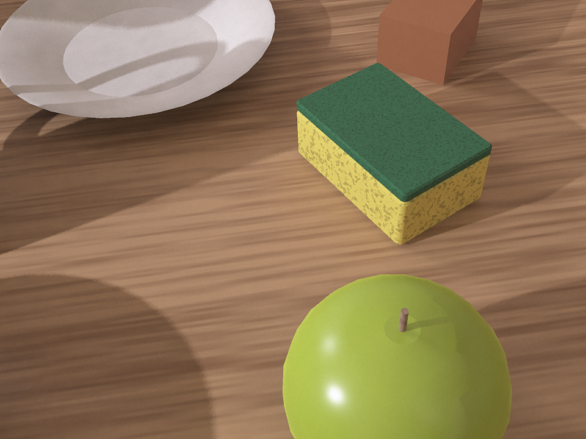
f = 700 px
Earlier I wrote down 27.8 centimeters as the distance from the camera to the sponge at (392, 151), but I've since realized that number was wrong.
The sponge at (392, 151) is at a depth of 34.1 centimeters.
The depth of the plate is 46.5 centimeters.
